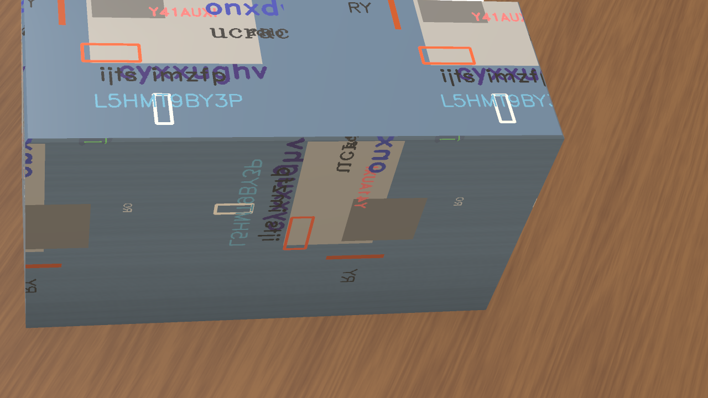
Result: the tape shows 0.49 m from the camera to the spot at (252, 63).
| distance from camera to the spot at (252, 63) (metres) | 0.49 |
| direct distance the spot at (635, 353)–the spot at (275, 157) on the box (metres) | 0.2 |
